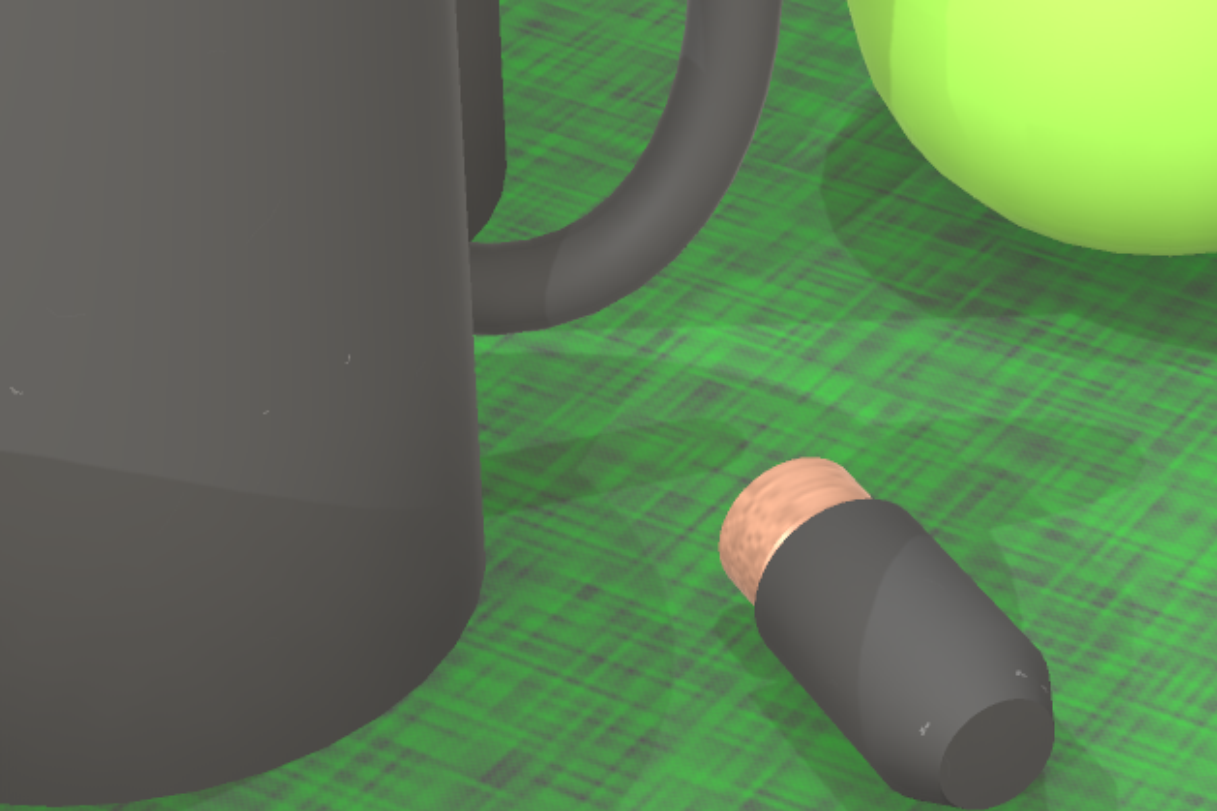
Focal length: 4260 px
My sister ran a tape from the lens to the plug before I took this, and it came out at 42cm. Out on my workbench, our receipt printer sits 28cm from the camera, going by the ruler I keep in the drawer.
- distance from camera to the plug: 42cm.
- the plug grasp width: 2cm.
